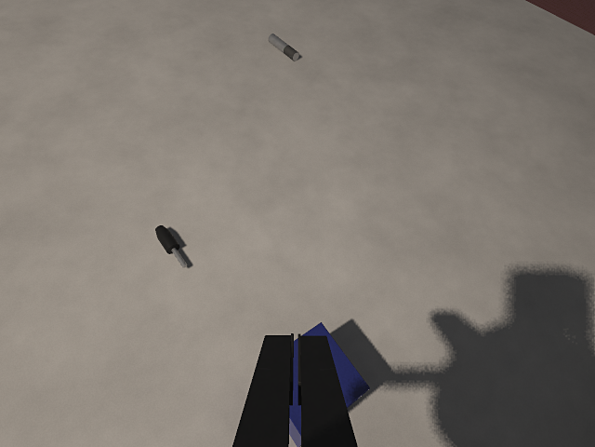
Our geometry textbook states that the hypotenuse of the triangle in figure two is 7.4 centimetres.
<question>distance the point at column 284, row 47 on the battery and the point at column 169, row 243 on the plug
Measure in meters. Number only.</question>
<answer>0.274</answer>
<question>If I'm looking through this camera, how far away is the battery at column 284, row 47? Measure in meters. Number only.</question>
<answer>0.444</answer>
